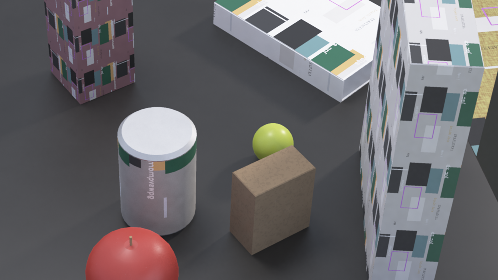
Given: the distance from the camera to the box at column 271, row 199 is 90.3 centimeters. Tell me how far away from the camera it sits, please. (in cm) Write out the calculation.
Depth = 90.3 cm, as given
Answer: 90.3 cm
